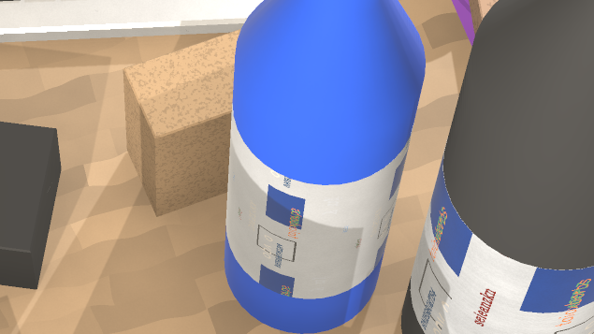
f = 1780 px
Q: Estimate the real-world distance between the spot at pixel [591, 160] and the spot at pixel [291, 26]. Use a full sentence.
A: Between the spot at pixel [591, 160] and the spot at pixel [291, 26], the distance is 12 cm.
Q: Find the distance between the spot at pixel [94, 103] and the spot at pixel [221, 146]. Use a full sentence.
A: The 3D distance between the spot at pixel [94, 103] and the spot at pixel [221, 146] comes to 10 cm.
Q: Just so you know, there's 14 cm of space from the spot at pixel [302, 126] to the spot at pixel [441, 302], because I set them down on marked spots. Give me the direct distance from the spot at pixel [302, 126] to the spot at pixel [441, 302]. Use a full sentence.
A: The vector from the spot at pixel [302, 126] to the spot at pixel [441, 302] has a length of 14 cm.
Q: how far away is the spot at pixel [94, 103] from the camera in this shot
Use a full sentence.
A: The range from the camera to the spot at pixel [94, 103] is 98 cm.
